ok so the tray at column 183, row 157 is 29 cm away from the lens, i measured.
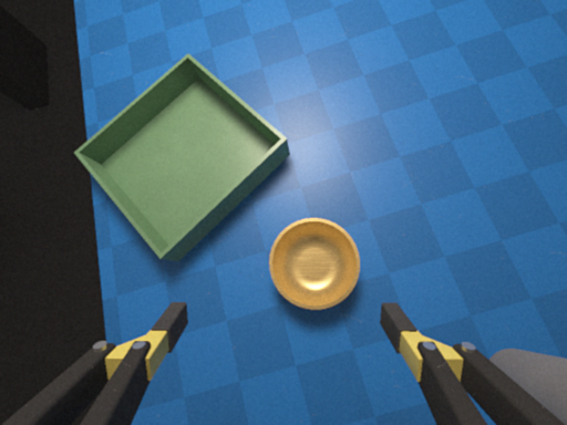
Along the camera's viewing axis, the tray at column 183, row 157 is 29 cm out.
